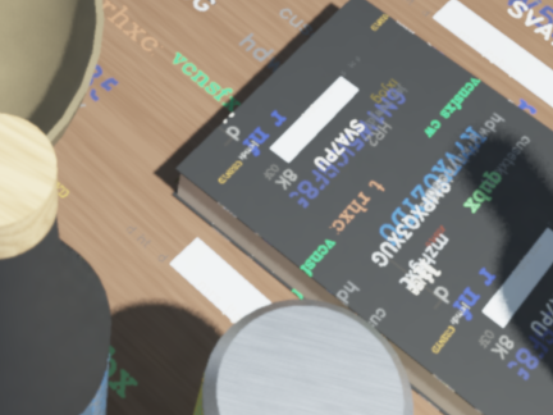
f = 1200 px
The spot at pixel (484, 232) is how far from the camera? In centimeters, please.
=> Approx. 52.5 cm.
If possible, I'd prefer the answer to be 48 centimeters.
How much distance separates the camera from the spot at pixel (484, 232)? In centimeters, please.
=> Approx. 52.5 cm.
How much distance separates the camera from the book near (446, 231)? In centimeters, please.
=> Approx. 52.2 cm.
